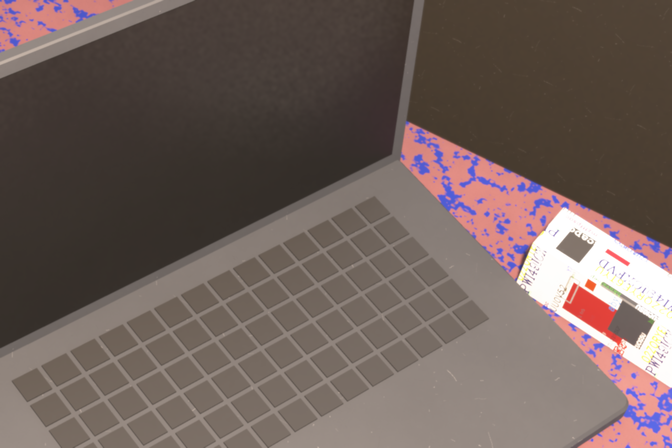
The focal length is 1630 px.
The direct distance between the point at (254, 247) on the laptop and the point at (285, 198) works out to 36 mm.
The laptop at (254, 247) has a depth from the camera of 991 mm.
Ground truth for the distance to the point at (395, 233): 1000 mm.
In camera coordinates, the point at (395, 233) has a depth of 1000 mm.
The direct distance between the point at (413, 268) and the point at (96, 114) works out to 245 mm.
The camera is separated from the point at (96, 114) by 827 mm.
